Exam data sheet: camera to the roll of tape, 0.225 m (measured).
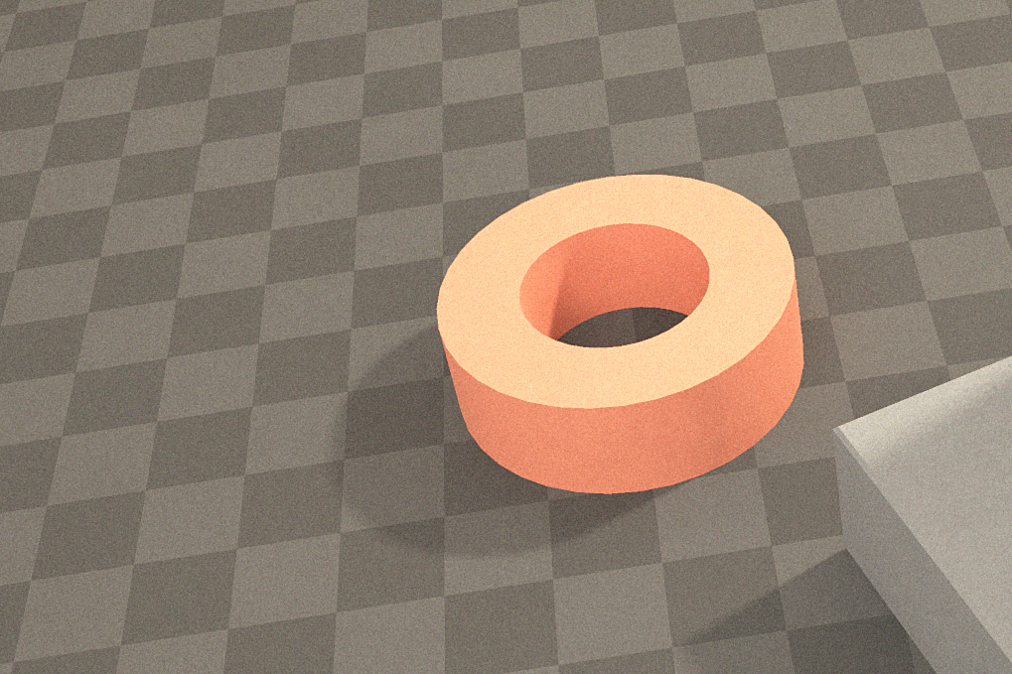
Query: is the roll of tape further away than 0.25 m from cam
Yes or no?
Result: no
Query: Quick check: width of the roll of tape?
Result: 0.042 m
